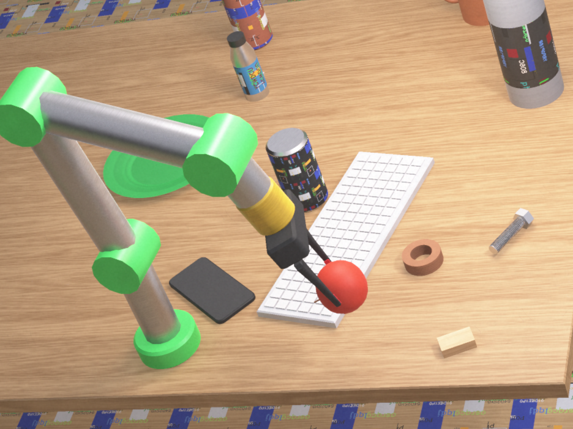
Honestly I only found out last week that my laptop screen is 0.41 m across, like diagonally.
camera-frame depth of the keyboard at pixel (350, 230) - 2.36 m.
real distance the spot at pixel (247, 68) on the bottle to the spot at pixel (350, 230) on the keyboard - 0.45 m.
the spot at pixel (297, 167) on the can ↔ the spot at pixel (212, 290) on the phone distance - 0.22 m.
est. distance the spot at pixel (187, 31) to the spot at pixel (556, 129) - 0.83 m.
